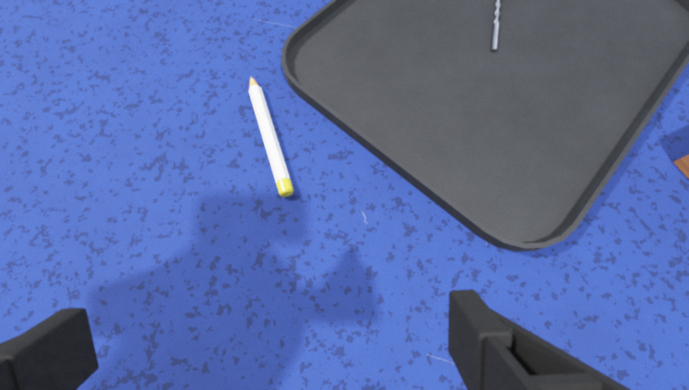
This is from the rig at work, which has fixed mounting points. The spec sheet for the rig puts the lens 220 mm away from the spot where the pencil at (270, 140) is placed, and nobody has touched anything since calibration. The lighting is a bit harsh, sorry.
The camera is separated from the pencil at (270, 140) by 220 mm.
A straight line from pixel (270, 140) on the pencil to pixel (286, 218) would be 57 mm long.
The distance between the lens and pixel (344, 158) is 225 mm.
